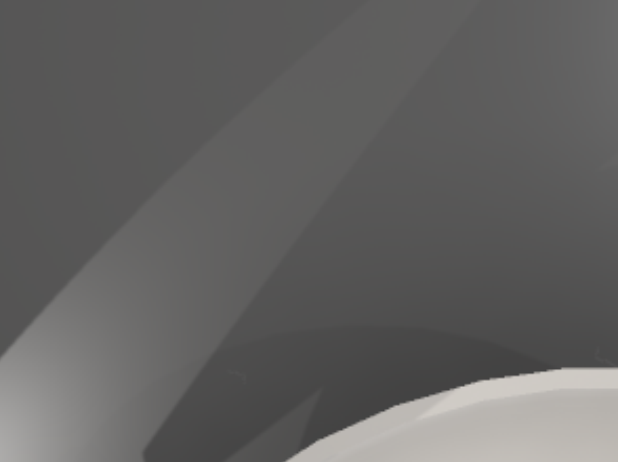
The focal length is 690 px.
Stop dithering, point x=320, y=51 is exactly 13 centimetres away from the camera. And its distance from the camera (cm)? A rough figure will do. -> It's 13 centimetres away.
